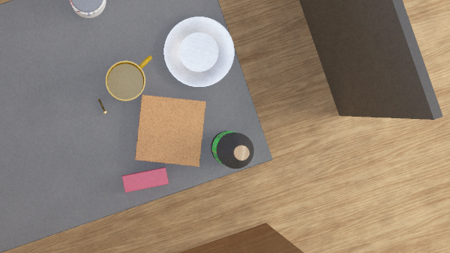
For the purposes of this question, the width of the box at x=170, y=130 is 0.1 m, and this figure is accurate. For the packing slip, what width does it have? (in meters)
0.1
